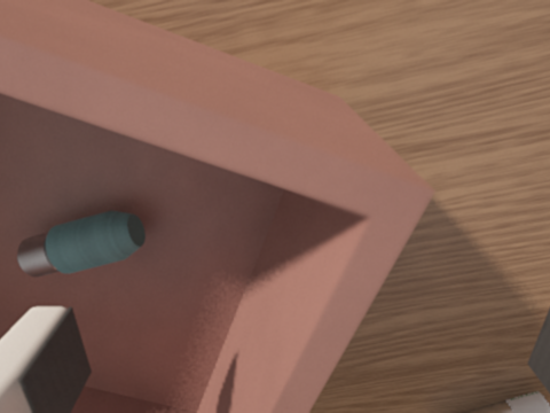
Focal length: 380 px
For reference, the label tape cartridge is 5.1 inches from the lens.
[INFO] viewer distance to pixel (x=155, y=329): 6 inches
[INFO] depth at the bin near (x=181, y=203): 5 inches
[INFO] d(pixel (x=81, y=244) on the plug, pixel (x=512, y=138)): 6 inches
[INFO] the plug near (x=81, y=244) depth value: 5 inches
